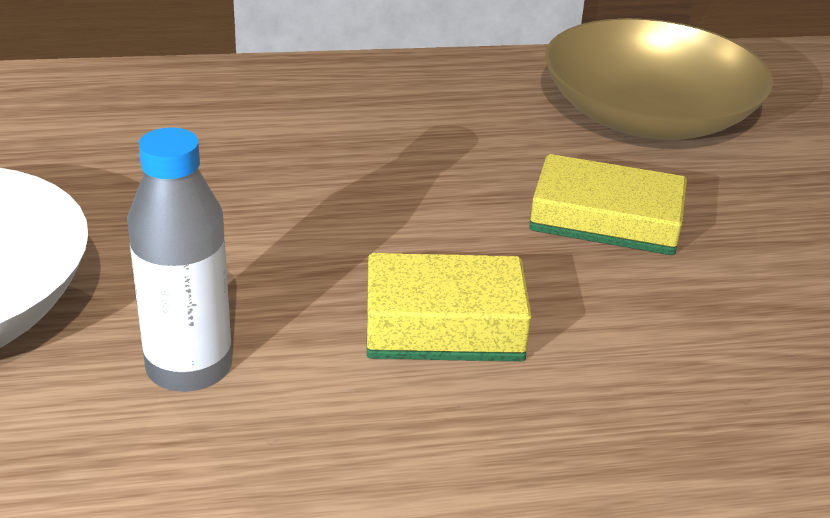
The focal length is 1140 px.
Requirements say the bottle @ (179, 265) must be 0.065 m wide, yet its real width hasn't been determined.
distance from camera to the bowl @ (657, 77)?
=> ~0.987 m
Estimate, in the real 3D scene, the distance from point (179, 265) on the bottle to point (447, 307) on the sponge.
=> ~0.16 m
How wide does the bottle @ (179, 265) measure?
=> ~0.049 m
